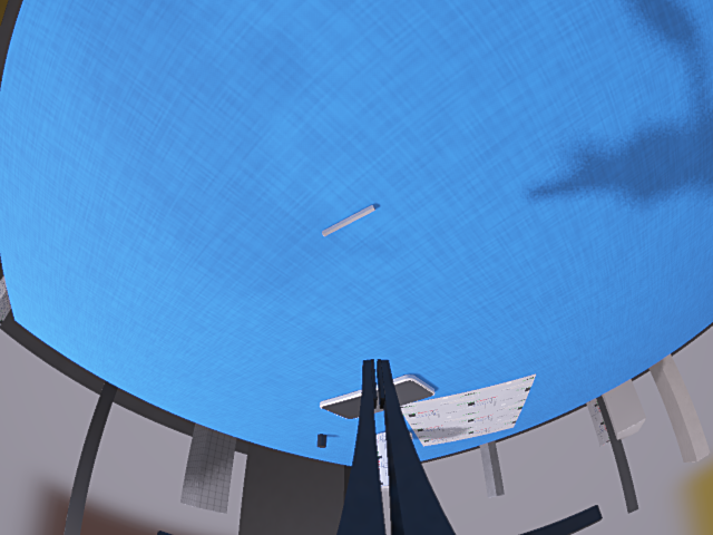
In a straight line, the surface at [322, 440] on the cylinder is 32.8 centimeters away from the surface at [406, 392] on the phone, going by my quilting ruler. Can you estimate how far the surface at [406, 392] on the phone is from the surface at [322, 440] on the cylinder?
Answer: 32.8 centimeters
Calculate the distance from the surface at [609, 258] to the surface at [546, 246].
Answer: 11.4 centimeters
